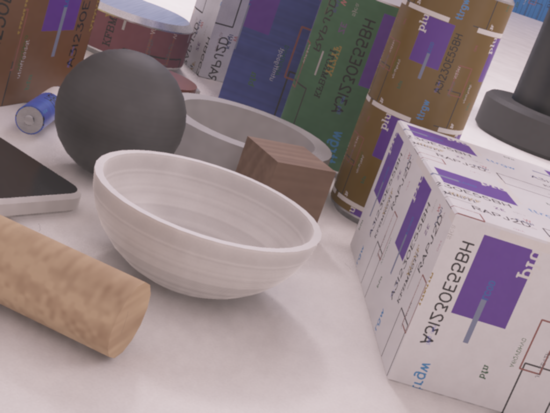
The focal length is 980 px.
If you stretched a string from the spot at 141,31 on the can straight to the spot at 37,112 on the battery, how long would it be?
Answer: 8.5 inches
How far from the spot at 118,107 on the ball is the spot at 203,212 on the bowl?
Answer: 2.3 inches
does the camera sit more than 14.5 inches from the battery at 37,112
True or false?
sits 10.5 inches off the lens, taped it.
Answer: false
